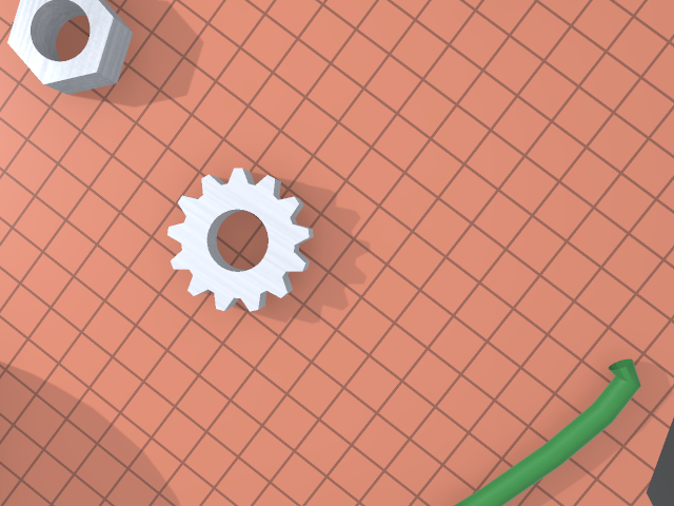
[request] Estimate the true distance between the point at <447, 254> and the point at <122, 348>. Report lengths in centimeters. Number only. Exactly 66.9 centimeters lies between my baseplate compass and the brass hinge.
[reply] 9.5
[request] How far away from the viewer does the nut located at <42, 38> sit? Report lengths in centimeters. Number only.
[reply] 18.4
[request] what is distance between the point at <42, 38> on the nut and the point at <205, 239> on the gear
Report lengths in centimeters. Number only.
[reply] 7.1
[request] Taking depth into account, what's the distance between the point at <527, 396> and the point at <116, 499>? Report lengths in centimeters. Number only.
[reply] 12
